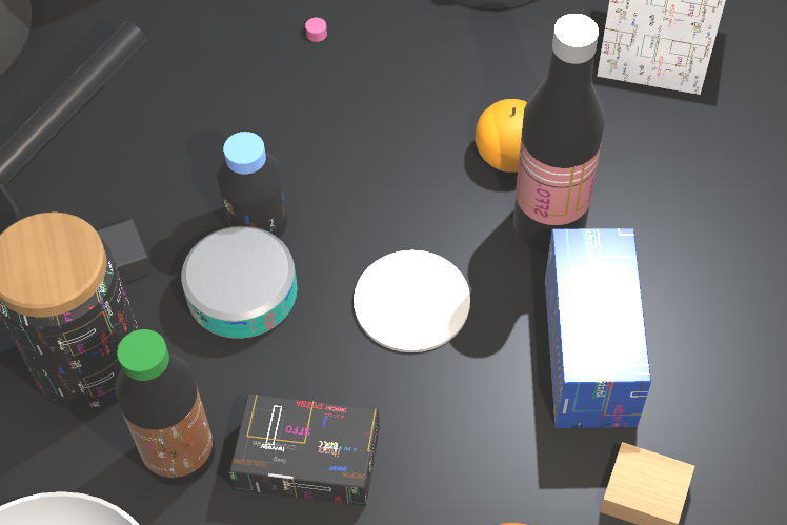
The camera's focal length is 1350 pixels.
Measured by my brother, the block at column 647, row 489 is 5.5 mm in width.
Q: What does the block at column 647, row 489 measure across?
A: That 5.5 mm doesn't fit this picture. I'd estimate 5.5 cm.
